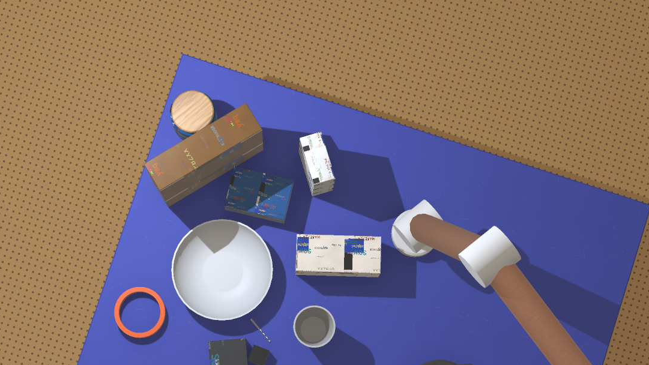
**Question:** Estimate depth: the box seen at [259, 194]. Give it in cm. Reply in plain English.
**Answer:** The box seen at [259, 194] sits about 359 centimeters away.

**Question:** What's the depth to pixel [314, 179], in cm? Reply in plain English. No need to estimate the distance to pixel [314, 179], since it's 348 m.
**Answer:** About 348 centimeters, going by the photo. Is 348 m a typo?

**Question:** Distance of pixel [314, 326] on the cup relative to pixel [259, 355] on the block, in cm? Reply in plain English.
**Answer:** The distance is about 12 centimeters.

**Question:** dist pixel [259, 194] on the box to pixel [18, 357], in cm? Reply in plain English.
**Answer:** 90 centimeters or so.

